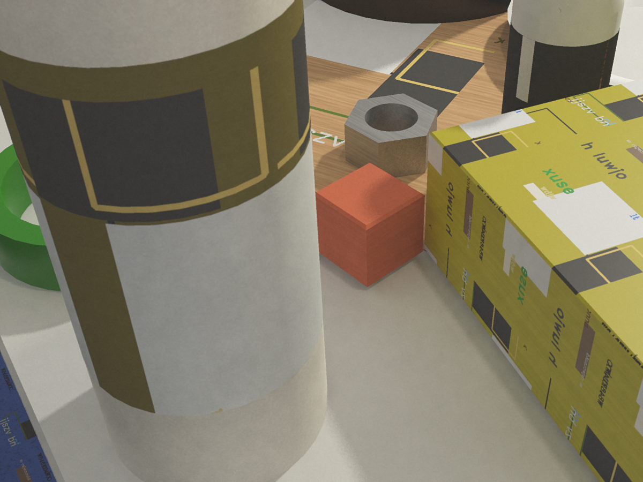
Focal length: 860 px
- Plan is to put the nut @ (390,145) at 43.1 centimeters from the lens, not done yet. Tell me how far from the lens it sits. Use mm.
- Roughly 382 mm.
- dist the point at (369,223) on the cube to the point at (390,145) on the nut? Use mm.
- Roughly 73 mm.
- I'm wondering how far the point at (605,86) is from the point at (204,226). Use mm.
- Roughly 228 mm.
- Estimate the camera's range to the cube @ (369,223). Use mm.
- Roughly 320 mm.
